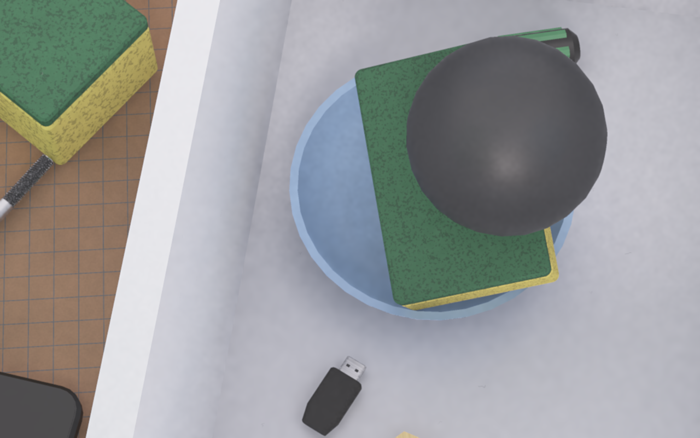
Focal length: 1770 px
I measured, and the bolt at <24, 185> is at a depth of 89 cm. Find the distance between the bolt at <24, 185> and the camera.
89 cm.
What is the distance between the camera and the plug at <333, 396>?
84.1 cm.
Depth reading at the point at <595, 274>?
87.5 cm.
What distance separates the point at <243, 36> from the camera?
76.5 cm.
